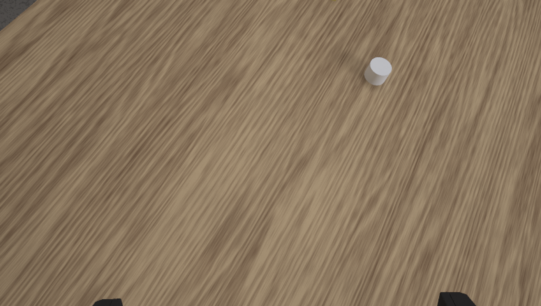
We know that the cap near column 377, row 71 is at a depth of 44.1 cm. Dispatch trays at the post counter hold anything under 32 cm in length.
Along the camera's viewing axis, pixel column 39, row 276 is 32.6 cm out.
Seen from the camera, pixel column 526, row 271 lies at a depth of 38.7 cm.
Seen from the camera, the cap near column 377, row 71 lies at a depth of 44.1 cm.
